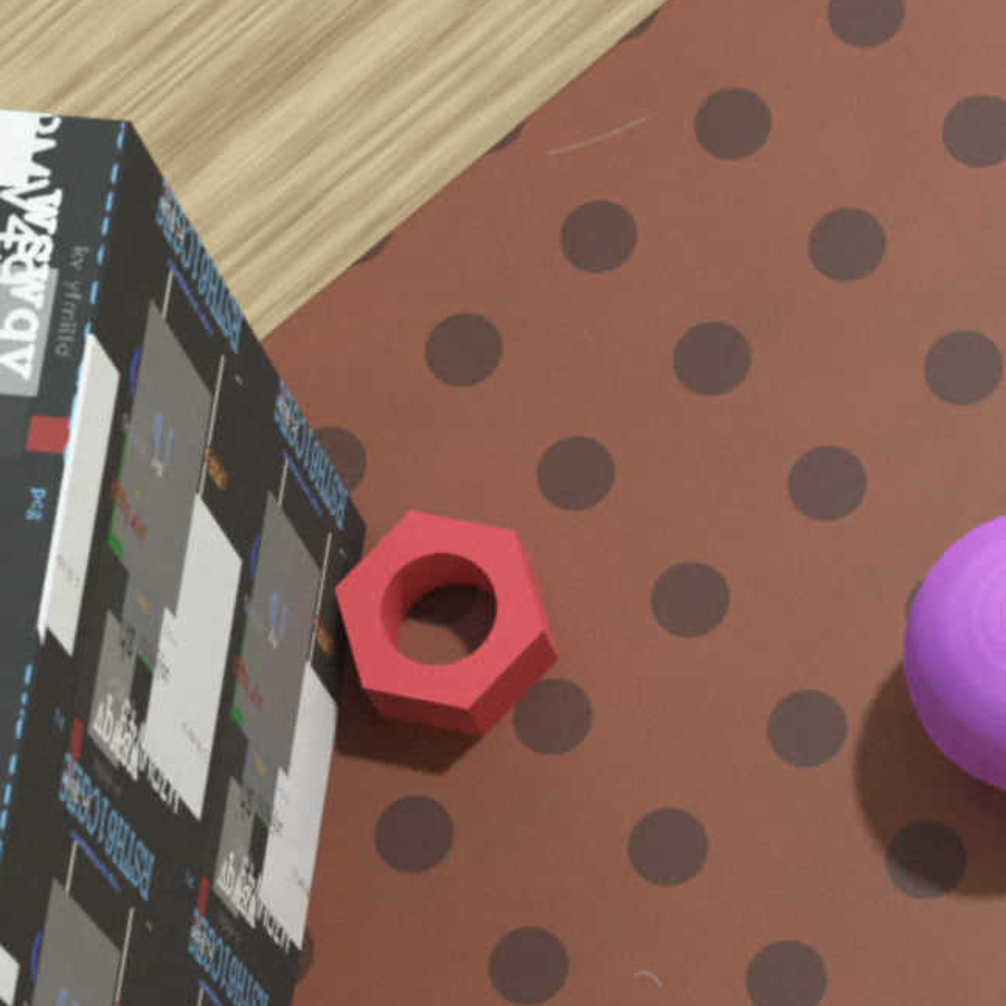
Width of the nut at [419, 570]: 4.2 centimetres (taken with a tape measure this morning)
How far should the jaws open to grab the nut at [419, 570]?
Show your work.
Physical span ≈ 4.2 cm (as stated)
So the width is 4.2 cm.
